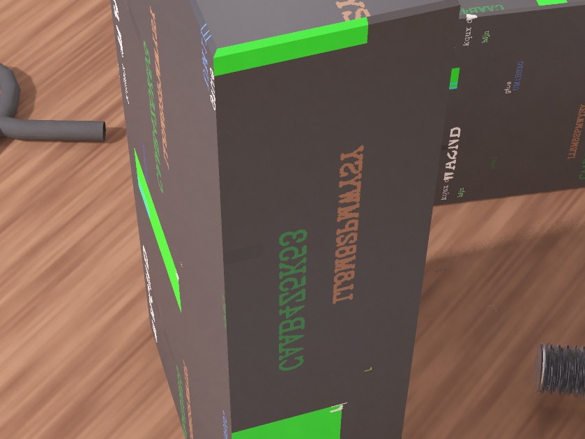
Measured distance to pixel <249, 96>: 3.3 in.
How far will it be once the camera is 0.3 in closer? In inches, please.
3

